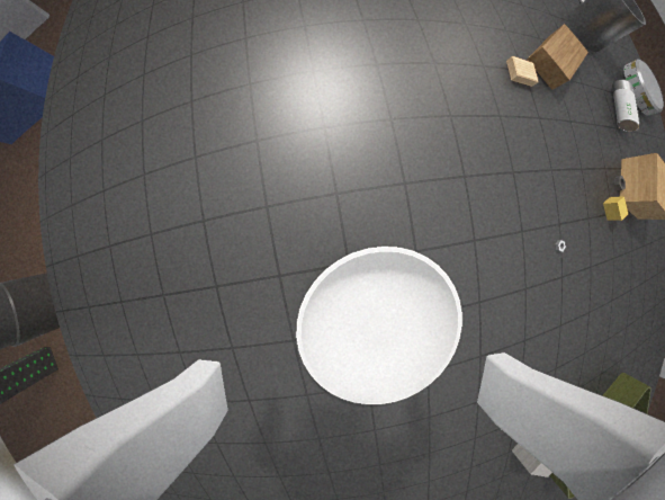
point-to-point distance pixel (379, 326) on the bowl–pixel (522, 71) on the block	268mm
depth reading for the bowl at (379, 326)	210mm
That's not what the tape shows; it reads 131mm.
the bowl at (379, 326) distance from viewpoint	131mm
